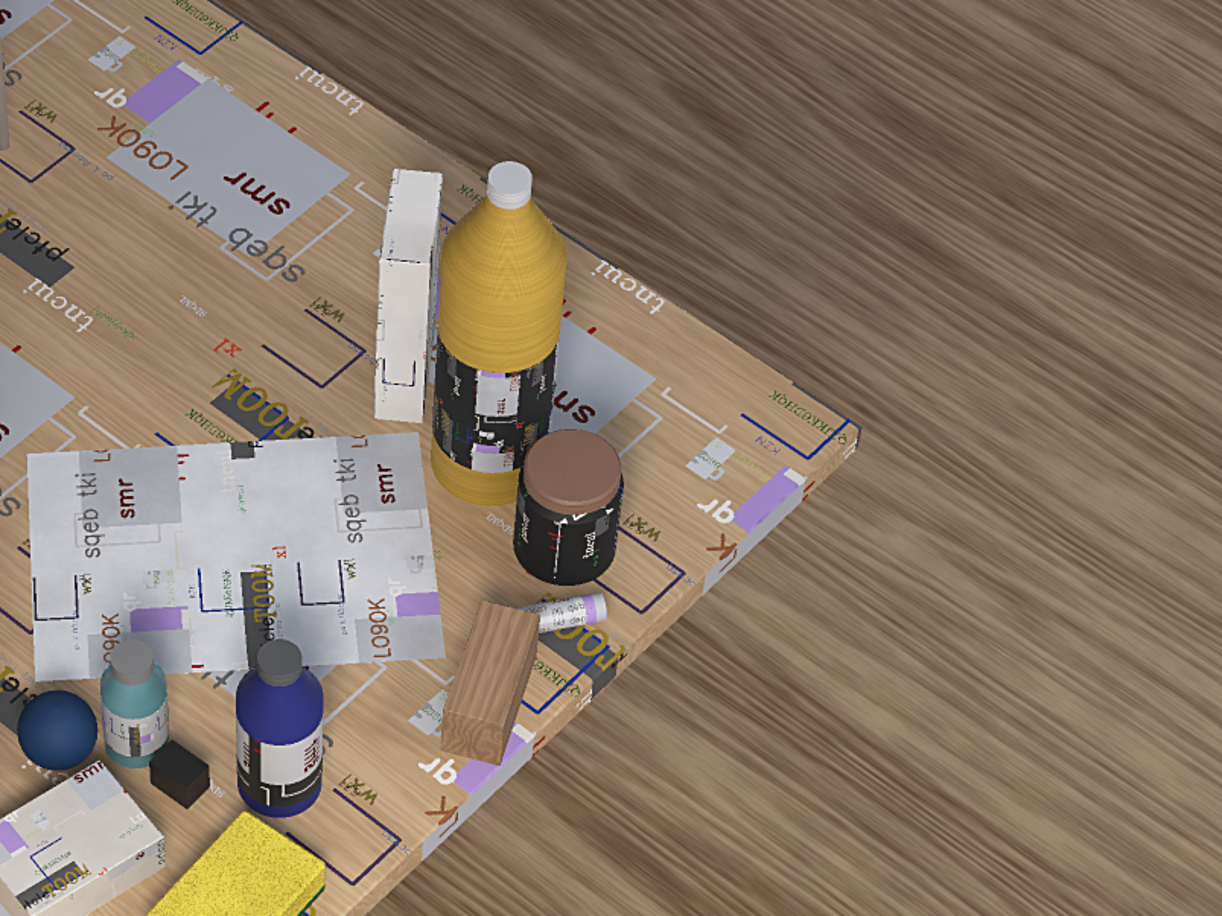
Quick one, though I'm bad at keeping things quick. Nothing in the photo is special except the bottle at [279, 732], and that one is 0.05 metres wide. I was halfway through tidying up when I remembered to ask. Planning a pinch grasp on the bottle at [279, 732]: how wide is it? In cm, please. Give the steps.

Real size = 5.0 cm (your figure)
No estimate is needed, so the answer is 5.0 cm.
